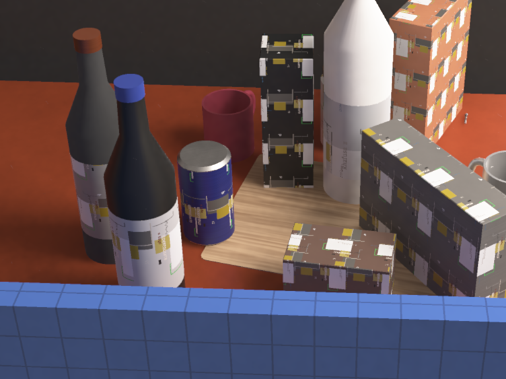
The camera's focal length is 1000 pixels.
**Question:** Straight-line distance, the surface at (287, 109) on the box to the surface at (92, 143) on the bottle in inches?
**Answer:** That's roughly 10.8 inches.

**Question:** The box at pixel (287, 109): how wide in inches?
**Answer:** It measures about 2.7 inches.

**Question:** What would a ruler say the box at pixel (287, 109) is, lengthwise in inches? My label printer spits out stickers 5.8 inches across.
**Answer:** 8.4 inches, roughly.

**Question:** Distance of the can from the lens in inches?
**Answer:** Looks like 48 inches.

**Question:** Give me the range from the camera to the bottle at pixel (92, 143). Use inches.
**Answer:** It's 44.9 inches away.

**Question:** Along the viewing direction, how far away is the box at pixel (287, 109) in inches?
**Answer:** Around 51.5 inches.

